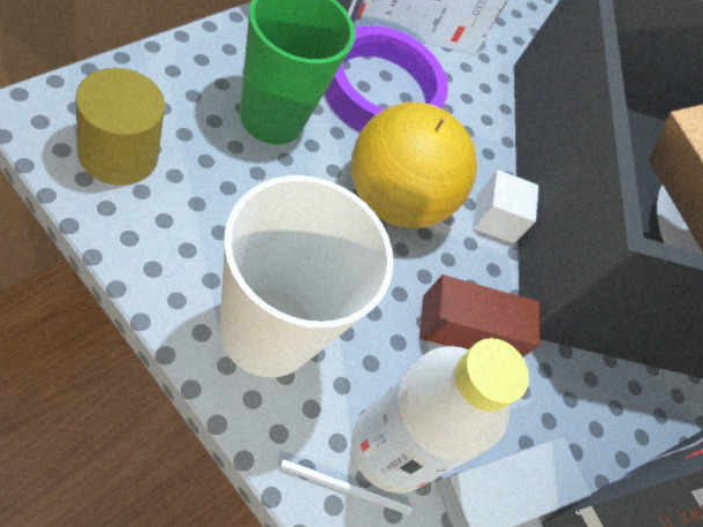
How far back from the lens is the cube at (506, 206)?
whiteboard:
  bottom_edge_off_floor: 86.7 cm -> About 49.8 cm
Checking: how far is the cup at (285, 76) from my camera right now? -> About 43.6 cm
